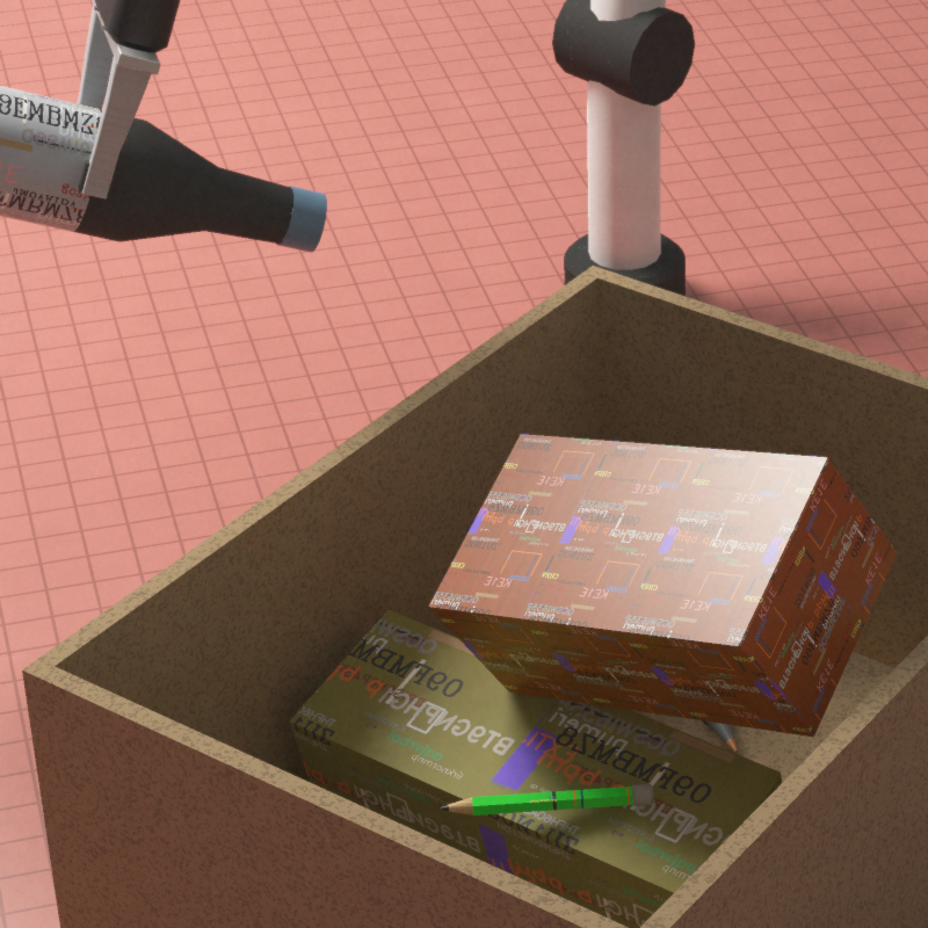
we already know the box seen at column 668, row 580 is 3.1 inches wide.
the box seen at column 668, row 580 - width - 3.1 inches
